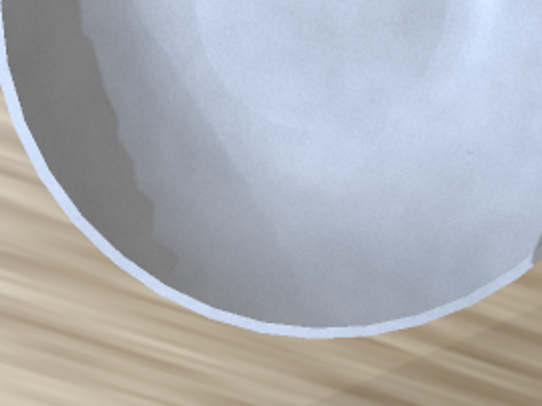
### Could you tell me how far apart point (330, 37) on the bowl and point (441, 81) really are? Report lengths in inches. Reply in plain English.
Point (330, 37) on the bowl and point (441, 81) are 1.3 inches apart.

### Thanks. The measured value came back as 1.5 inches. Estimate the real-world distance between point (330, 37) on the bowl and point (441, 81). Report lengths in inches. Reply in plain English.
The segment joining point (330, 37) on the bowl and point (441, 81) has a length of 1.5 inches.

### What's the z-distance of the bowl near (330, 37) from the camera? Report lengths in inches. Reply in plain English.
Relative to the camera, the bowl near (330, 37) sits at a depth of 12.6 inches.

